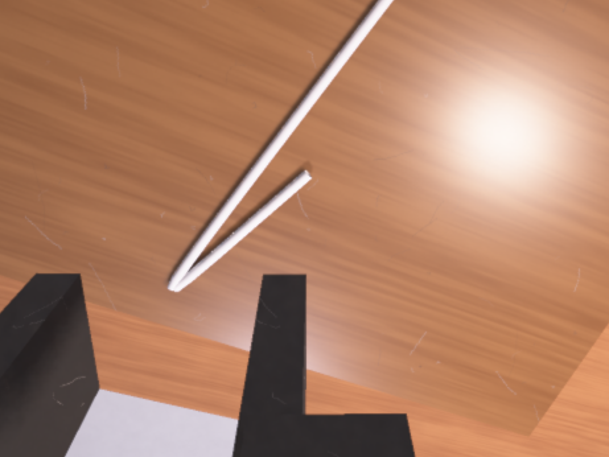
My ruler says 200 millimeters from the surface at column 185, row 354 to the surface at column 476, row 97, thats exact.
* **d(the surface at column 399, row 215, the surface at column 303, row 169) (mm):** 53
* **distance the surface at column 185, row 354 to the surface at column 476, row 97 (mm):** 200
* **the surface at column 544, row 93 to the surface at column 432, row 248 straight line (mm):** 91
